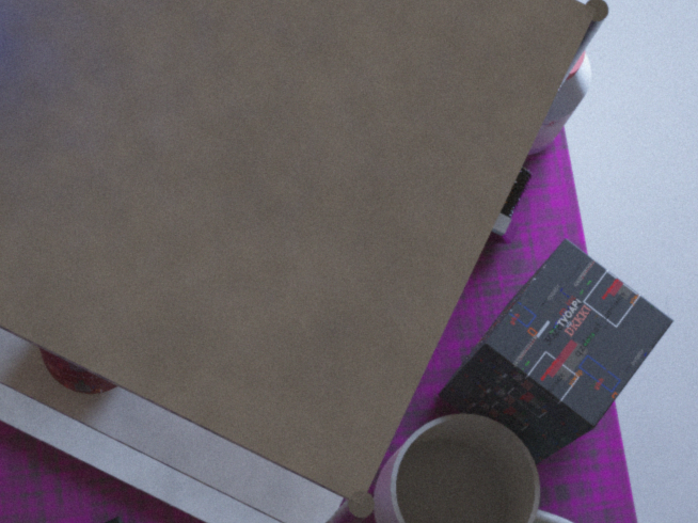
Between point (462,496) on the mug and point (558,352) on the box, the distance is 201 millimetres.
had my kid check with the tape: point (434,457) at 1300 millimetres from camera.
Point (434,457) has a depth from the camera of 1300 millimetres.
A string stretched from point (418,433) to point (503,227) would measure 173 millimetres.
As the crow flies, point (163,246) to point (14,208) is 66 millimetres.
